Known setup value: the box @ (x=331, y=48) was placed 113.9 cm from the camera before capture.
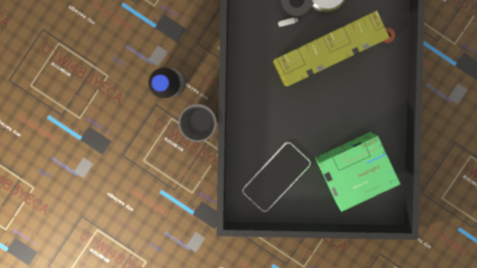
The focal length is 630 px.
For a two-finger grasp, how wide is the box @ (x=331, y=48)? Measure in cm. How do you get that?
Depth ≈ 113.9 cm (given)
Edge pixels: (324, 35), (337, 62)
Span in pixels = √((337 − 324)² + (62 − 35)²) = 30 px
True span = depth × span in pixels / focal length = 113.9 × 30 / 630 = 5.4 cm
